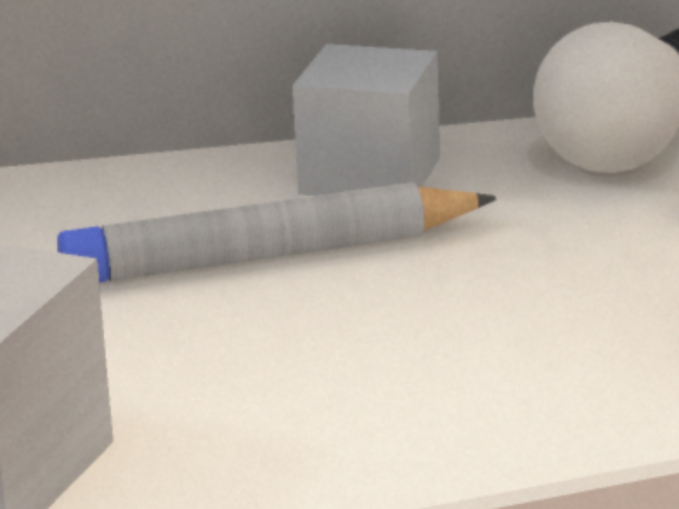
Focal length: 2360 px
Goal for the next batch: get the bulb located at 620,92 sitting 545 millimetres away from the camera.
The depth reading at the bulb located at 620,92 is 573 millimetres.
